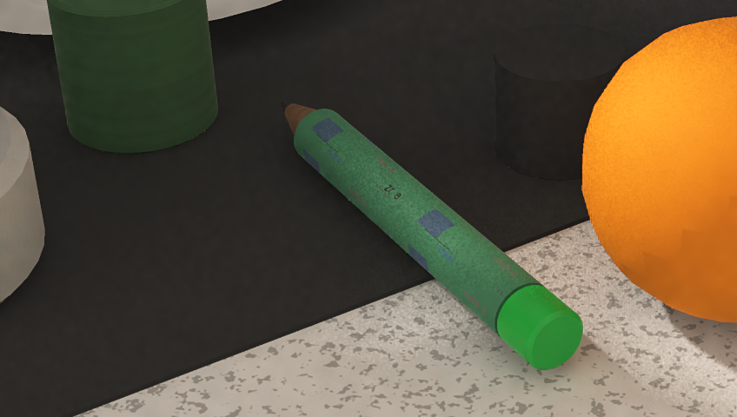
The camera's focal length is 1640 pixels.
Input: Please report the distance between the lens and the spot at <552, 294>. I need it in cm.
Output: 39cm
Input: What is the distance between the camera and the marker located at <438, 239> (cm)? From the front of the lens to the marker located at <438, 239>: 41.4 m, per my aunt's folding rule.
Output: Roughly 41.4cm. The 41.4 m figure must have the wrong number or unit.
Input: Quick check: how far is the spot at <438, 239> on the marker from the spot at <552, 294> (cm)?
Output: 3.8cm
